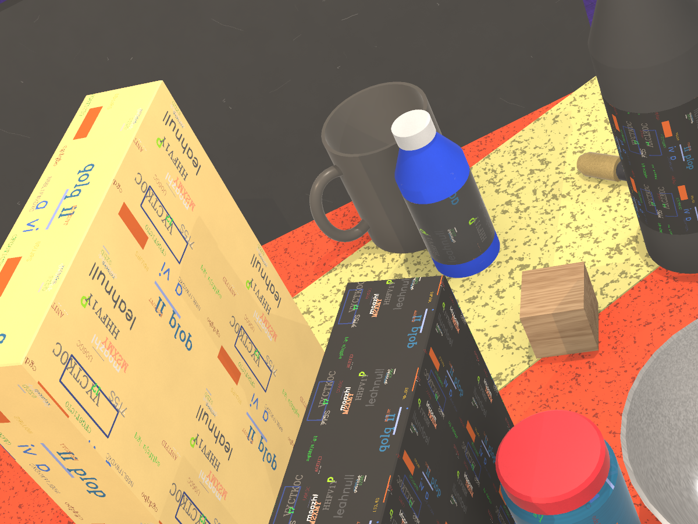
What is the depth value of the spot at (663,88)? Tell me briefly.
713 mm from the camera.

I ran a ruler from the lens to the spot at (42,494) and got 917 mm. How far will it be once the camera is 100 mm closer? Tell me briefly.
It works out to 817 mm.

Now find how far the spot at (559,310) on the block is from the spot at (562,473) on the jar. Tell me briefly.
It comes to 211 mm.

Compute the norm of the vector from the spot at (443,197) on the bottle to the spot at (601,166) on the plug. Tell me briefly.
I get 145 mm.

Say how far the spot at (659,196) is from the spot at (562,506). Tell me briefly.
Straight line: 275 mm.

